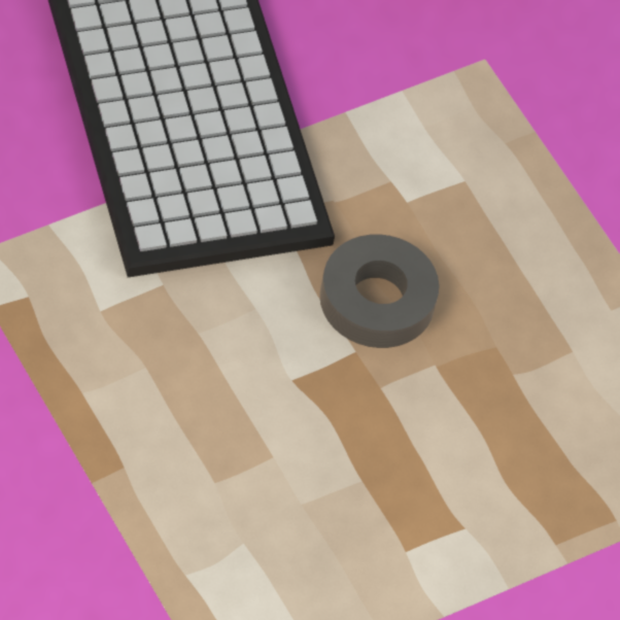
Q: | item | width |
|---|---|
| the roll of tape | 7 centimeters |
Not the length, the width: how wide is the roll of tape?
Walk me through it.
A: True span = 7.0 cm, as given
No estimate is needed, so the answer is 7.0 cm.
